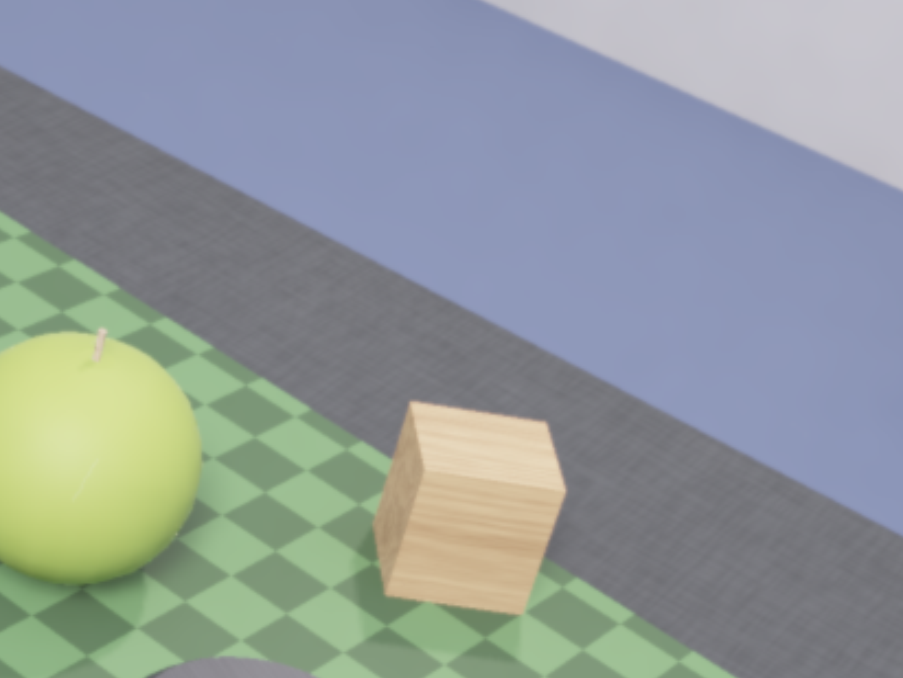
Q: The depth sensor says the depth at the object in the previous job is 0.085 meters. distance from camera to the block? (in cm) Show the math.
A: True size ≈ 5.7 cm
Edge pixels: (382, 495), (553, 522)
Size in the image = √((553 − 382)² + (522 − 495)²) = 173 px
Focal length ≈ 2600 px
Distance from the camera = focal length × true size ÷ size in the image = 2600 × 5.7 ÷ 173 = 85.7 cm
